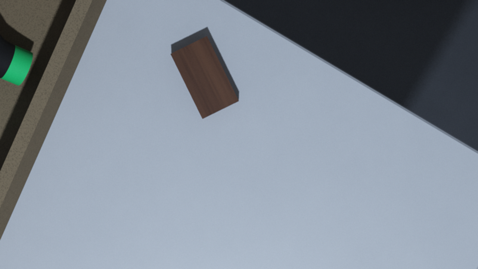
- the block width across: 1.3 inches
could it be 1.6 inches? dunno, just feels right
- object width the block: 1.3 inches
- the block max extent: 2.4 inches
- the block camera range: 41.8 inches
